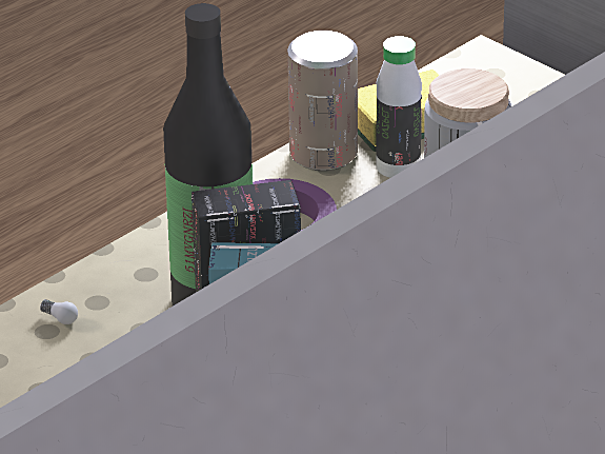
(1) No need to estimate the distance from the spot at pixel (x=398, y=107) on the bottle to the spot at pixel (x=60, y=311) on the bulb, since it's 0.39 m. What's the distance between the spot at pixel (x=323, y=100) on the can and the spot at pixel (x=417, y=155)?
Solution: approx. 0.11 m
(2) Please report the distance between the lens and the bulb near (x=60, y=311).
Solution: approx. 2.56 m
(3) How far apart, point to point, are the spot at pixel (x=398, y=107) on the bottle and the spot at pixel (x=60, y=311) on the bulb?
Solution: 0.39 m
